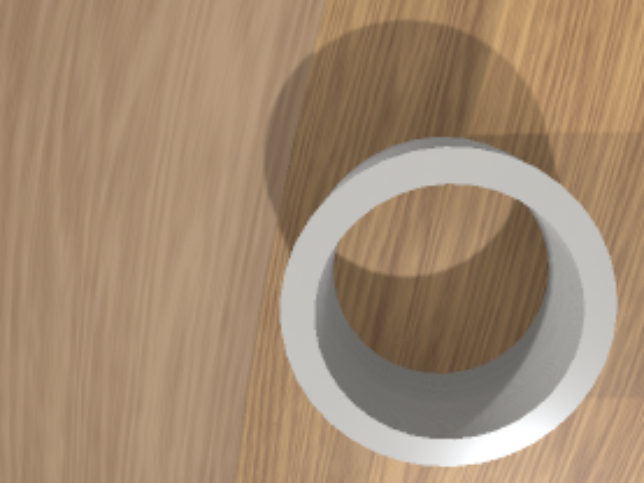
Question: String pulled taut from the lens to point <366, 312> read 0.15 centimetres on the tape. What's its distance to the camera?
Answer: Roughly 22.3 centimetres. The 0.15 centimetres figure must have the wrong number or unit.

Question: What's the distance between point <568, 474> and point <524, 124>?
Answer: ~14 centimetres.

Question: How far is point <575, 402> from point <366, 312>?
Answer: ~8.1 centimetres.

